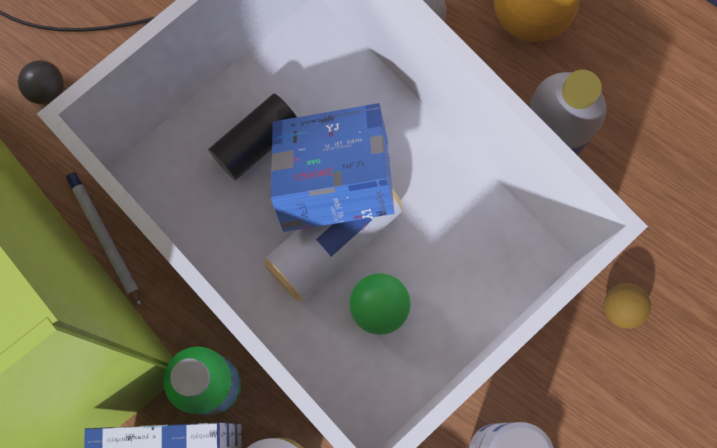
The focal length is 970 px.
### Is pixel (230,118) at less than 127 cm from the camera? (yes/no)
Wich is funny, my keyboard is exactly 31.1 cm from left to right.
Yes.

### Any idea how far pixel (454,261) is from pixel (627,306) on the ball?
Roughly 16.5 cm.

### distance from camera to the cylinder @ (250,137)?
Roughly 91.5 cm.

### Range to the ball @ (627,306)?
Roughly 88.8 cm.

